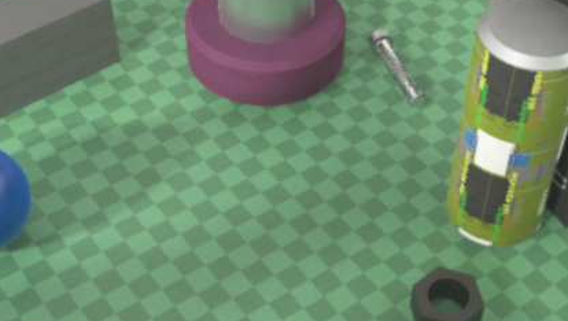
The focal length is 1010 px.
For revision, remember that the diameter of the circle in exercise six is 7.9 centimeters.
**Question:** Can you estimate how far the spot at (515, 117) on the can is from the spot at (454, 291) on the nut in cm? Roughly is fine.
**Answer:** 10 centimeters

